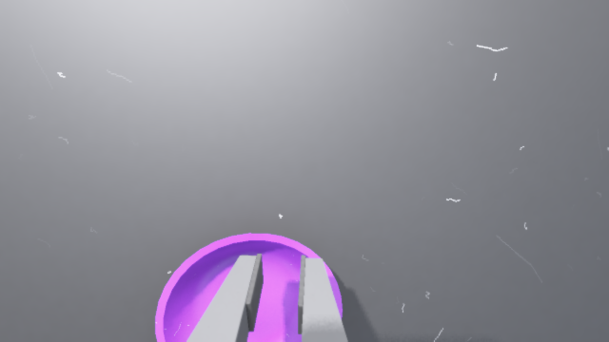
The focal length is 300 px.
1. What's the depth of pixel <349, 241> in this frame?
About 15.4 centimetres from the camera.
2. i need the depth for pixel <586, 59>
Roughly 16 centimetres from the viewpoint.
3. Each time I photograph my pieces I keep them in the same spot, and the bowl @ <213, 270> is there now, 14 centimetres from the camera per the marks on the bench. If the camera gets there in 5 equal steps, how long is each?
It works out to 2.8 centimetres.
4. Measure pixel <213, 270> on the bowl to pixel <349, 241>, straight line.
It comes to 6.7 centimetres.
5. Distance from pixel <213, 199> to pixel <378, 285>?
I get 9.6 centimetres.
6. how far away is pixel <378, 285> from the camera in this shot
The camera is 16.2 centimetres from pixel <378, 285>.
